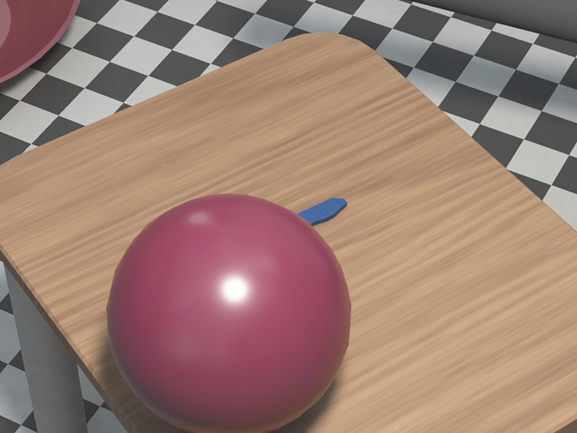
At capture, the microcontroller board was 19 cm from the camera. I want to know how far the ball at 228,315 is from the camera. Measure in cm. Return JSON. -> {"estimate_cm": 37.5}
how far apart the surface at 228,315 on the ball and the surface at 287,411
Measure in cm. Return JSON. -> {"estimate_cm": 3.4}
